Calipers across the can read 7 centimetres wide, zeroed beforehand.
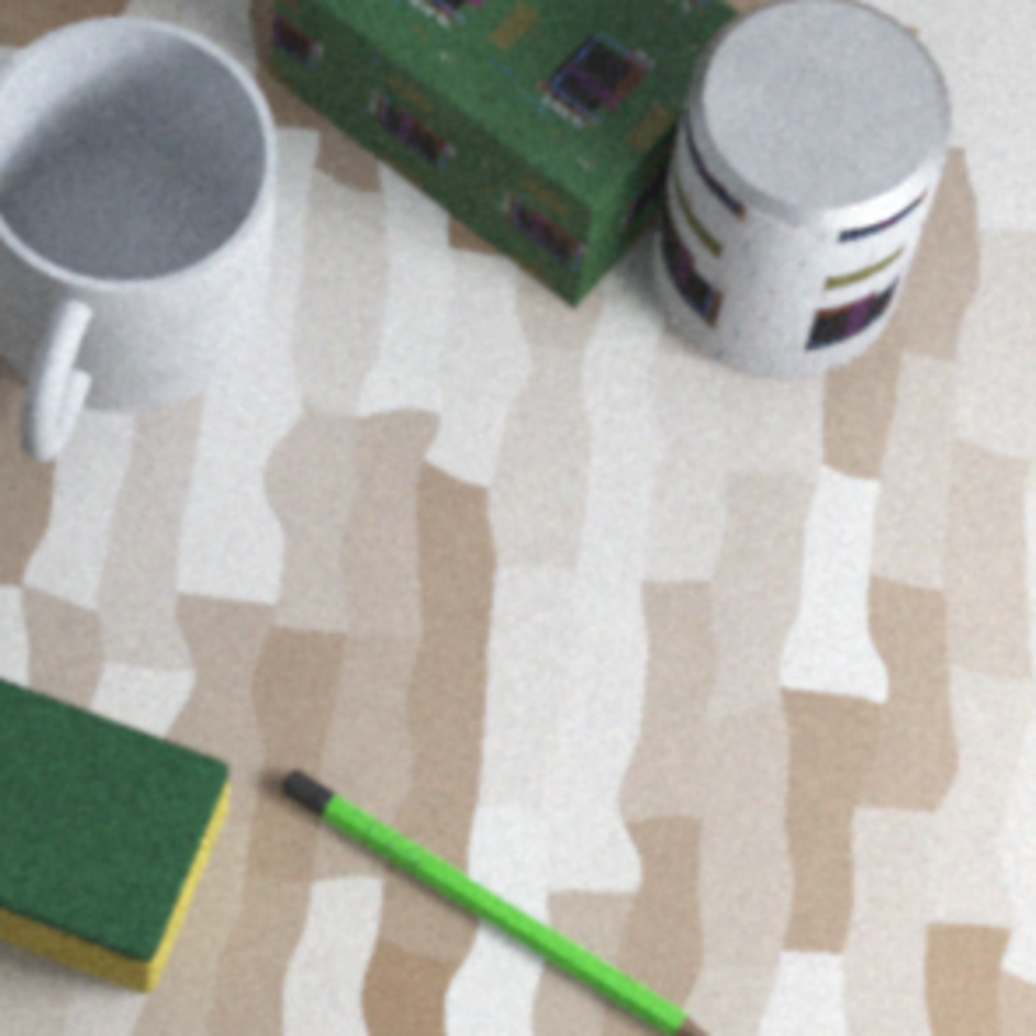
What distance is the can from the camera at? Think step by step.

Actual size: about 7.0 cm (your figure)
Endpoints: (676, 145), (922, 227)
Size in pixels = sqrt((922 - 676)^2 + (227 - 145)^2) = 259 px
Focal length: about 5280 px
Depth = focal length * actual size / size in pixels = 5280 * 7.0 / 259 = 142.7 cm
